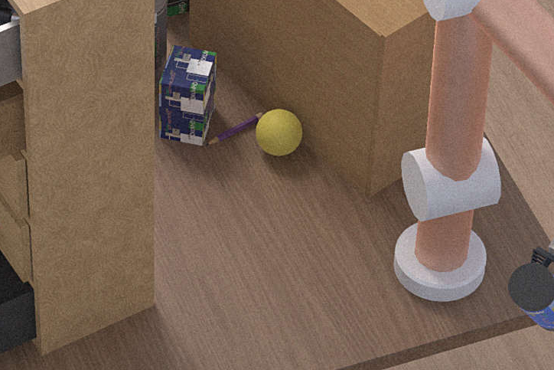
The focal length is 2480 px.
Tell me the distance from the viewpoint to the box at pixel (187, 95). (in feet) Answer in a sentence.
I'd say 11.5 ft.
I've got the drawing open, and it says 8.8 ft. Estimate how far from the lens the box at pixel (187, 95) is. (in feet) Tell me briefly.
8.8 ft from the camera.
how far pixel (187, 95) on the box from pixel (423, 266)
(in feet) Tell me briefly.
Straight line: 1 ft.
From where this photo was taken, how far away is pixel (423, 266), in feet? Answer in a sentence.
That's 8.5 ft.
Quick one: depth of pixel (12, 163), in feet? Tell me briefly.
Depth: 7.7 ft.
